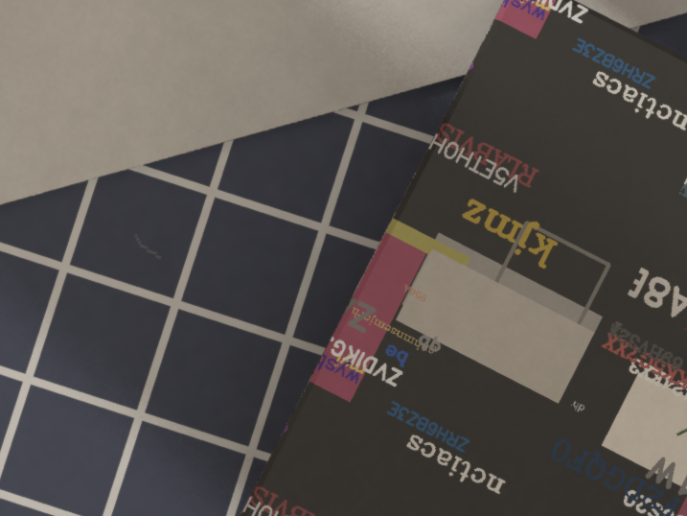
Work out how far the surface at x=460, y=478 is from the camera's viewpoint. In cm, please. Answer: That's 35.9 cm.
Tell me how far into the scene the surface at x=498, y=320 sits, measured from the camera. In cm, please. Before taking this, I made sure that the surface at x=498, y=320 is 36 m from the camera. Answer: Roughly 35.9 cm. The 36 m figure must have the wrong number or unit.
